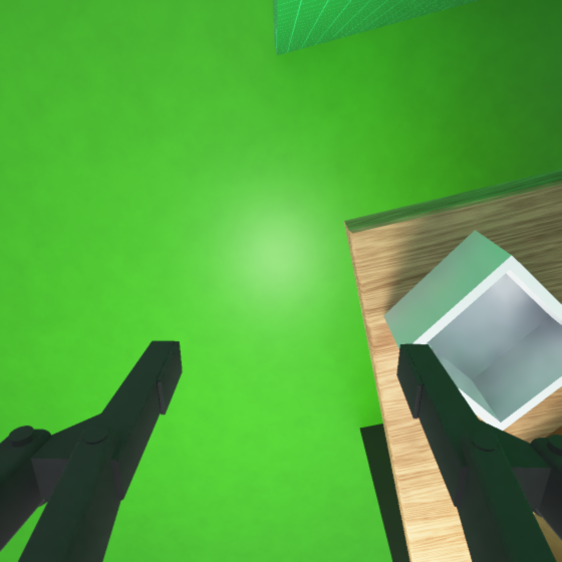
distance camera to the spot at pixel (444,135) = 100.2 cm.
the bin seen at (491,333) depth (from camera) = 34.2 cm.
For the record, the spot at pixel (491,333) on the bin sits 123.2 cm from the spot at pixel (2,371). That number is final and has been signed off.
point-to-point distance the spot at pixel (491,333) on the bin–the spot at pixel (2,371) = 123.2 cm.
